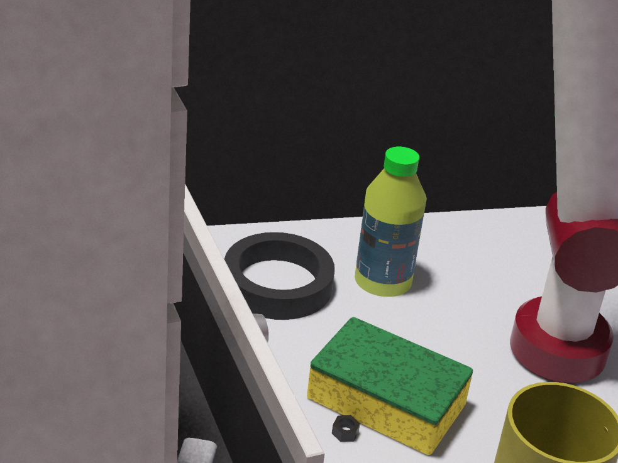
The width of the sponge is 0.081 metres.
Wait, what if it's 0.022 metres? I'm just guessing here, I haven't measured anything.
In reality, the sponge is 0.081 metres wide.
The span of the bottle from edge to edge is 0.054 metres.
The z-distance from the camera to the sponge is 0.866 metres.
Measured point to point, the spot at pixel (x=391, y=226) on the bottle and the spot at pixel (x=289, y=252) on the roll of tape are 0.119 metres apart.
